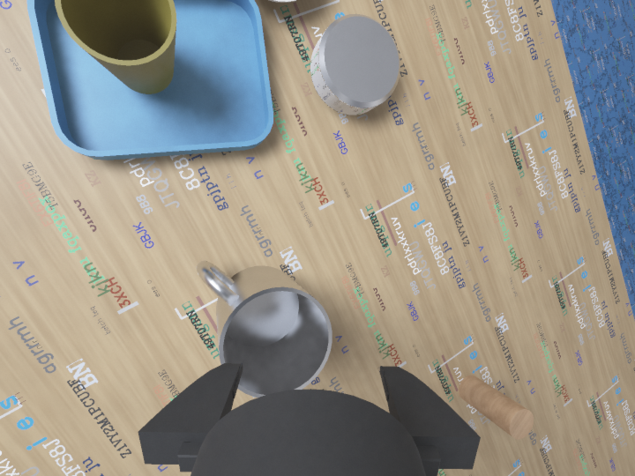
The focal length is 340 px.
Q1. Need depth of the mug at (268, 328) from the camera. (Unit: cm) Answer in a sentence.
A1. The camera is separated from the mug at (268, 328) by 34.4 centimetres.

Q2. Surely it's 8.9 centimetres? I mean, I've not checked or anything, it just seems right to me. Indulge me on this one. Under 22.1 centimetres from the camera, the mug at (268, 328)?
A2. No.

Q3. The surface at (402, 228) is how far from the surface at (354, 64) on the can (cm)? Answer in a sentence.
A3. The surface at (354, 64) on the can and the surface at (402, 228) are 17.8 centimetres apart.

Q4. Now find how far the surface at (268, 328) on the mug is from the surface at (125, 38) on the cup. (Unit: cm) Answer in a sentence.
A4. The straight-line distance between the surface at (125, 38) on the cup and the surface at (268, 328) on the mug is 28.5 centimetres.

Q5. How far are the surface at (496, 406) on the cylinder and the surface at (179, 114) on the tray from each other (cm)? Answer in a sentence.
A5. From the surface at (496, 406) on the cylinder to the surface at (179, 114) on the tray it is 44.7 centimetres.

